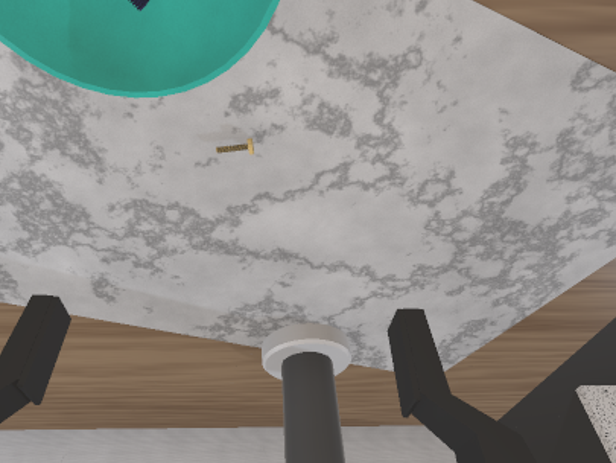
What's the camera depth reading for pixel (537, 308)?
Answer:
Approx. 44.2 cm.
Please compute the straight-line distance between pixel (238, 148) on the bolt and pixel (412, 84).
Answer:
Approx. 10.5 cm.
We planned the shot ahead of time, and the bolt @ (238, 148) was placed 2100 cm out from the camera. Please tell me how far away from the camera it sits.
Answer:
That 2100 cm doesn't fit this picture. I'd estimate 26.8 cm.
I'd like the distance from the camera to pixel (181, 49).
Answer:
Approx. 21.1 cm.
